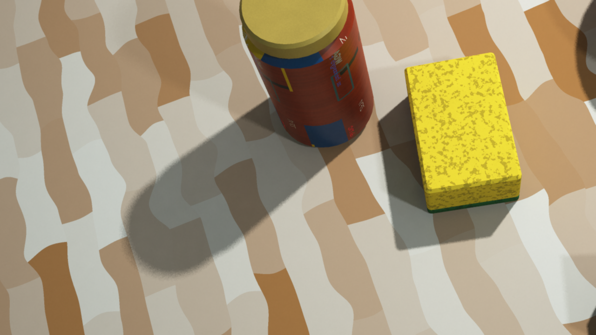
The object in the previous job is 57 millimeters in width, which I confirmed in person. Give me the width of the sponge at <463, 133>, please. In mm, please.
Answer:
61 millimeters.
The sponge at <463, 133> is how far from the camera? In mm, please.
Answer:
559 millimeters.
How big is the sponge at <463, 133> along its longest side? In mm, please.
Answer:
100 millimeters.
